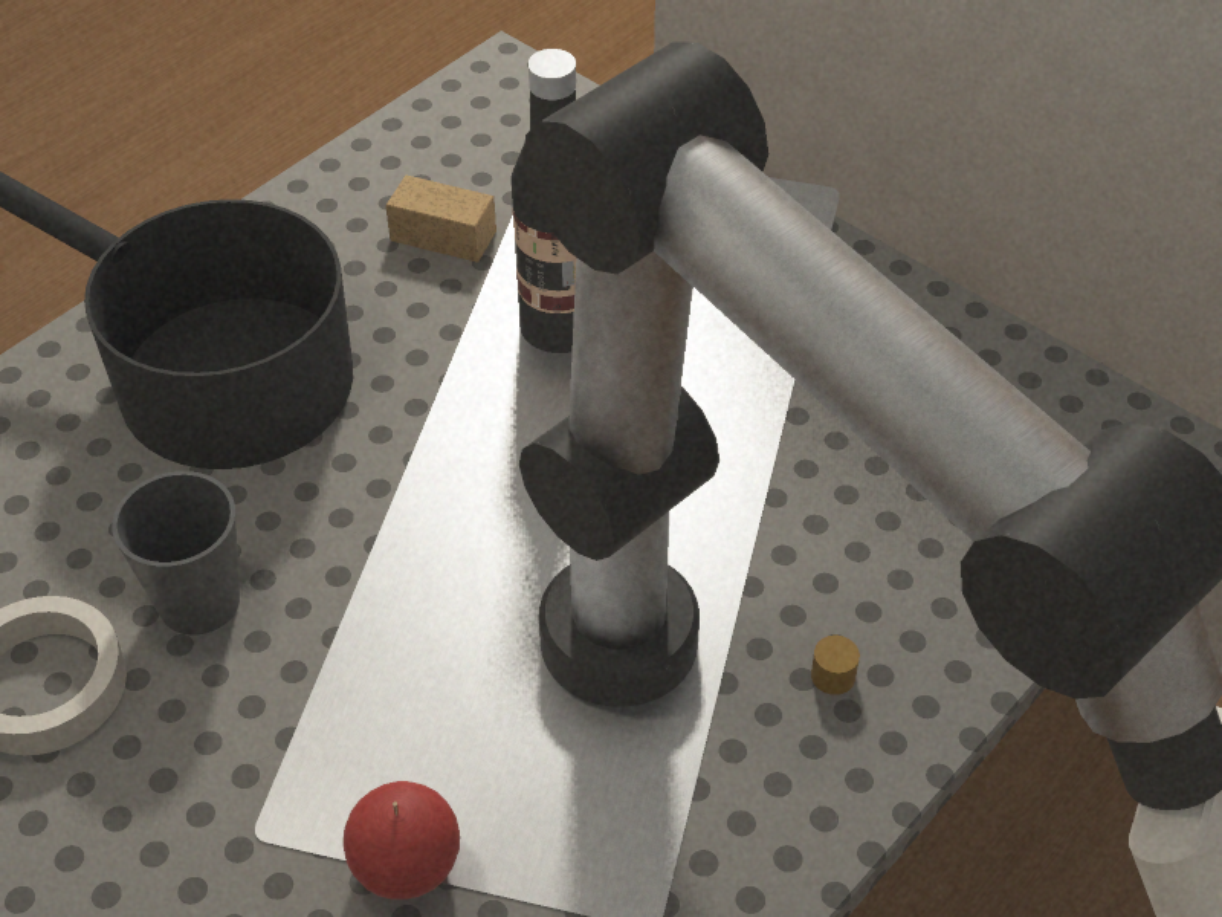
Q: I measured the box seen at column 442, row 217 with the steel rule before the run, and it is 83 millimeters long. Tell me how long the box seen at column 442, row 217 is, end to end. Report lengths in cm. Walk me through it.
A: True span ≈ 8.3 cm (from the question)
Answer: 8.3 cm
